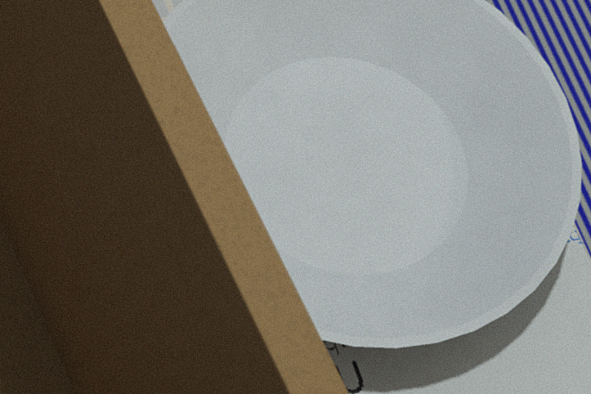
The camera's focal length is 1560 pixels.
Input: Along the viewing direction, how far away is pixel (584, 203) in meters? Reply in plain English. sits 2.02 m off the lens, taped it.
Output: That's given as 2.02 m.
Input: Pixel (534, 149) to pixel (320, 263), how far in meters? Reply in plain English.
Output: Straight line: 0.097 m.
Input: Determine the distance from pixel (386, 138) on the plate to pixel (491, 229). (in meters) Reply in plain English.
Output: I get 0.056 m.
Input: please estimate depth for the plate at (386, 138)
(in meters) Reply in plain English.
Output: 0.614 m.
